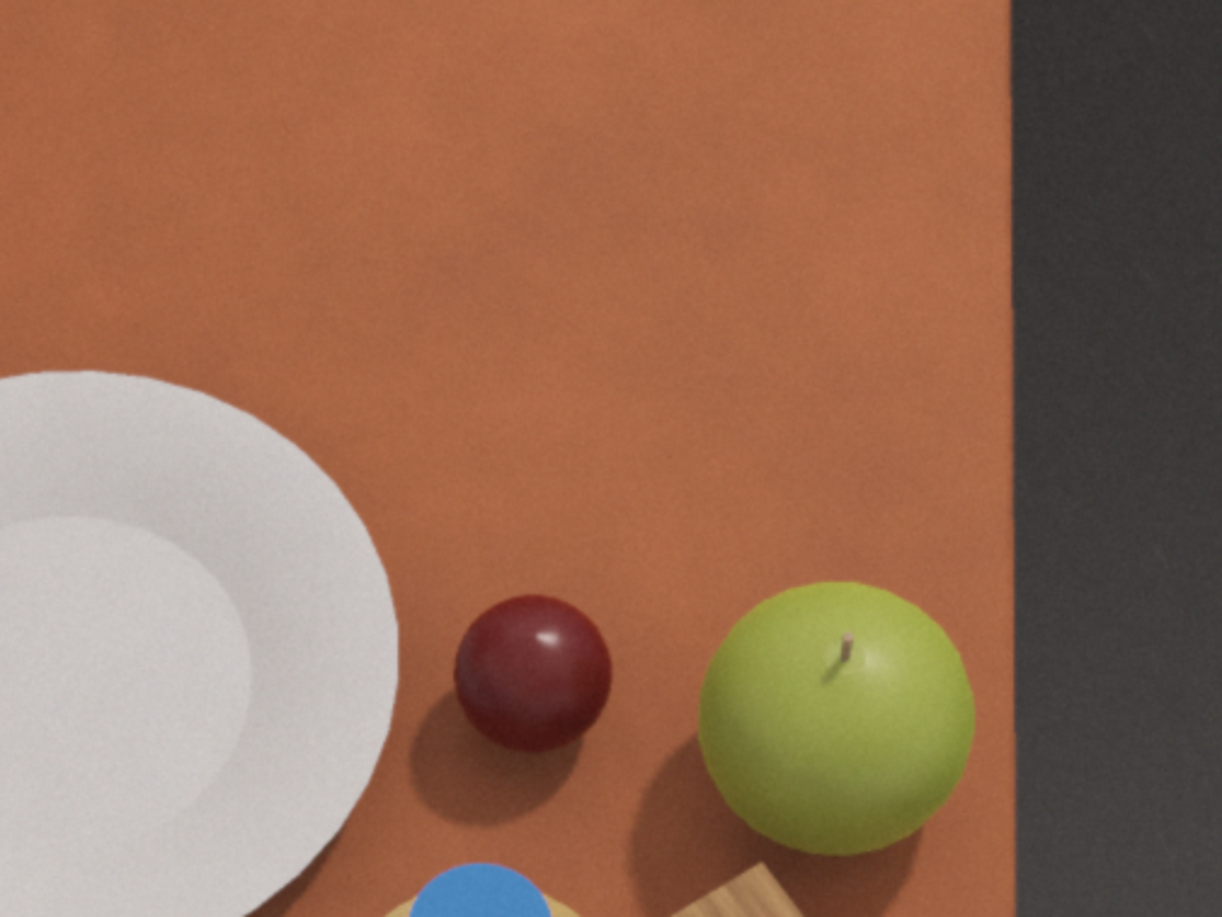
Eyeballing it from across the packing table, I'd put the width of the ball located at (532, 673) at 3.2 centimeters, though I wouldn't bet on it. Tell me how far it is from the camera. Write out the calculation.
Actual size ~ 3.8 cm
Endpoints: (454, 673), (609, 673)
Apparent size = 609 - 454 = 155 px
Focal length ~ 3810 px
Depth = focal length * actual size / apparent size = 3810 * 3.8 / 155 = 93.4 cm
